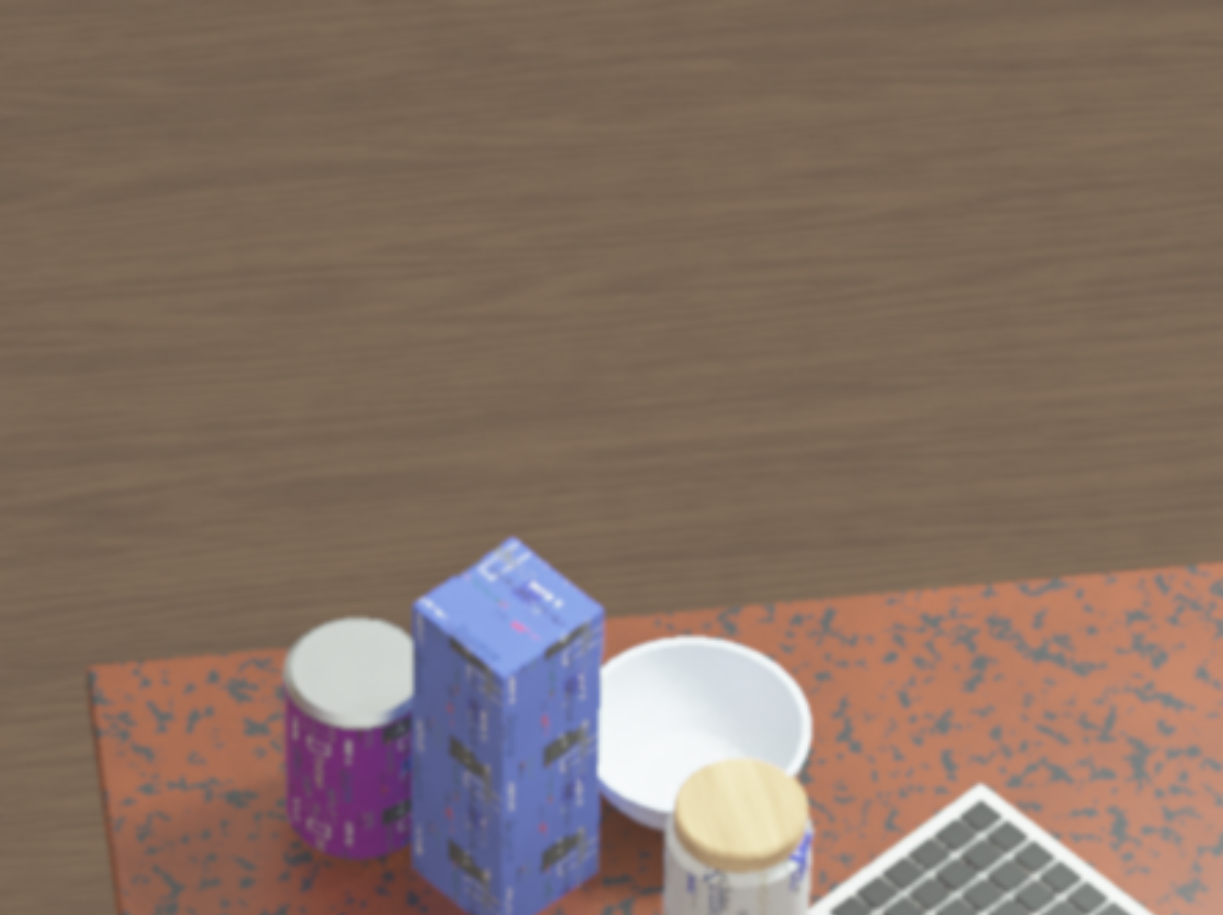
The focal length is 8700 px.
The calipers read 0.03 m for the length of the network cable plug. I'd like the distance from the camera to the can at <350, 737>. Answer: It's roughly 4.39 m from the lens.
